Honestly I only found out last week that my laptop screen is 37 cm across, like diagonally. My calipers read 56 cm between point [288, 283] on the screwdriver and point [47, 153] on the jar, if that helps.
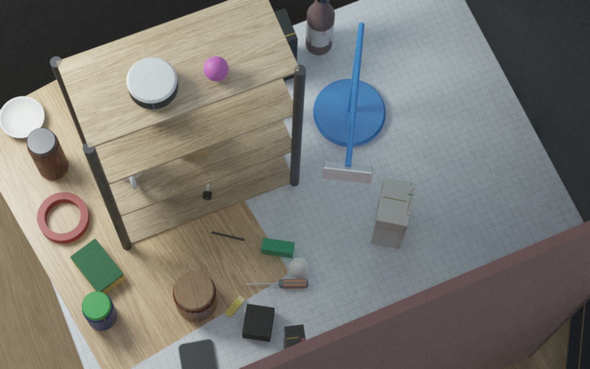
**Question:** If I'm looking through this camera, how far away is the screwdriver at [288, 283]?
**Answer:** It's 249 cm away.

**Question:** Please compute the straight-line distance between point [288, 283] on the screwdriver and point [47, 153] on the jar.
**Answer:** It's 56 cm, as stated.

